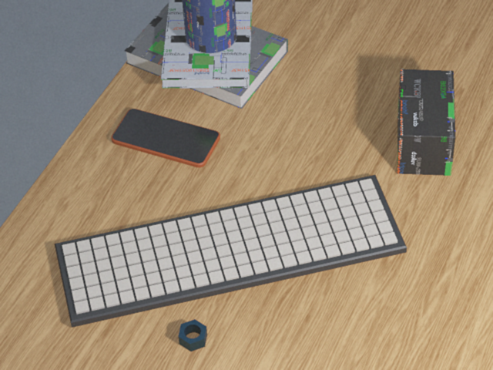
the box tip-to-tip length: 0.14 meters
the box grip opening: 0.07 meters
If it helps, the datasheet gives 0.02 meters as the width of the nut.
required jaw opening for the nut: 0.02 meters
